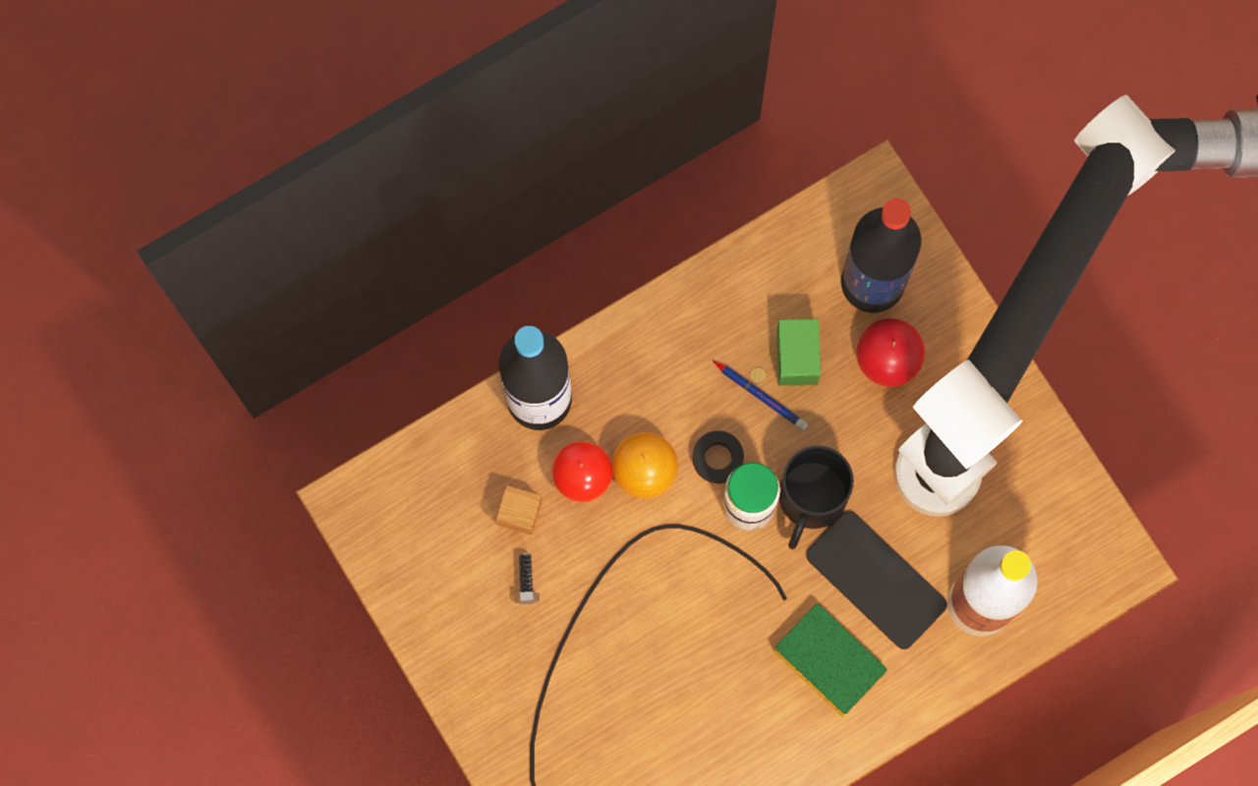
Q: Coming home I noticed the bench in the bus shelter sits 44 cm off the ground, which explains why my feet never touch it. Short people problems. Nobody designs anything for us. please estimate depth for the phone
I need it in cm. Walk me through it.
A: True span ≈ 15.9 cm
Opposite edges: (826, 532), (927, 628)
Span in pixels = √((927 − 826)² + (628 − 532)²) = 139 px
Focal length ≈ 2700 px
Depth = focal length × true span ÷ span in pixels = 2700 × 15.9 ÷ 139 = 308.8 cm
